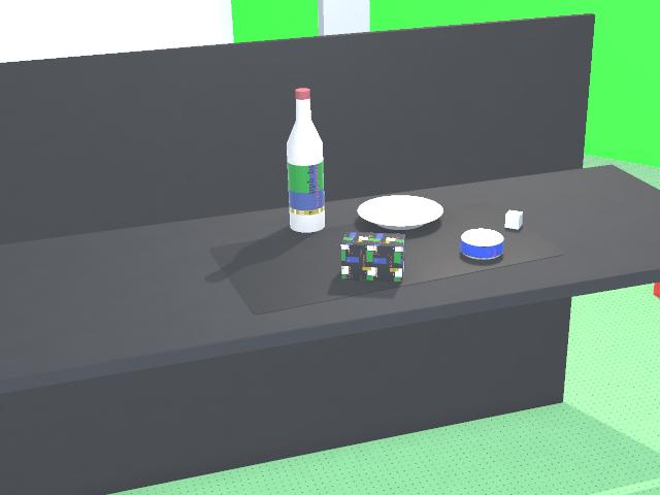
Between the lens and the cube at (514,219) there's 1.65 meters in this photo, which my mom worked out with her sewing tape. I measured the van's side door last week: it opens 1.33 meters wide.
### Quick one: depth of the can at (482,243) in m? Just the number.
1.53

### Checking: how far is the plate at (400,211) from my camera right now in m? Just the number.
1.74

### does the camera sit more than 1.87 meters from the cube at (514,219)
No

